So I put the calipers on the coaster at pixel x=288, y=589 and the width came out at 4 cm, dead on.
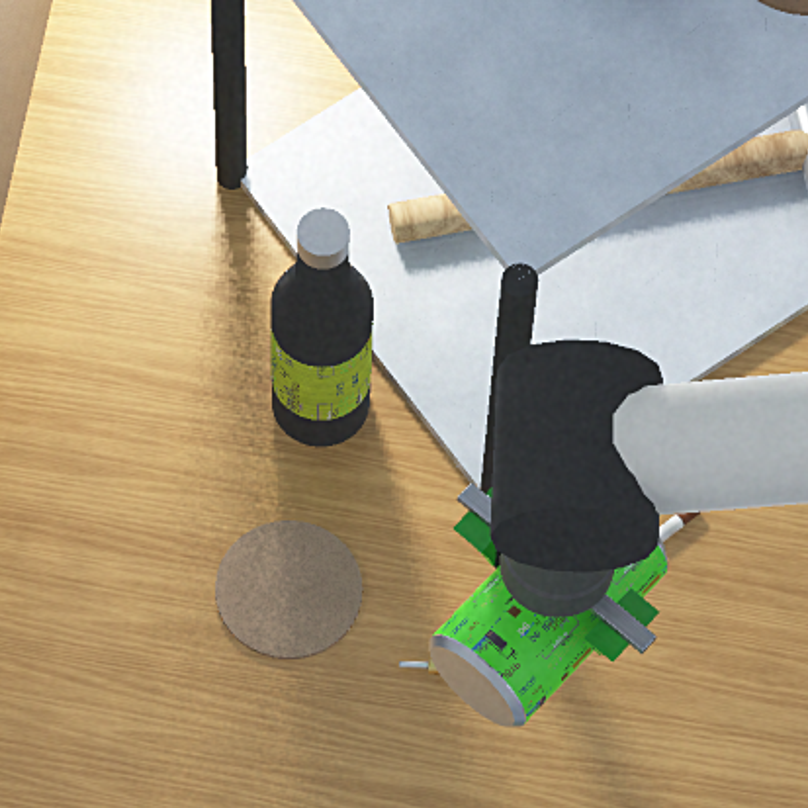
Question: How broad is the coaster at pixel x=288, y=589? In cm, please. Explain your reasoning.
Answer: Actual size = 4.0 cm, as given
So the width is 4.0 cm.
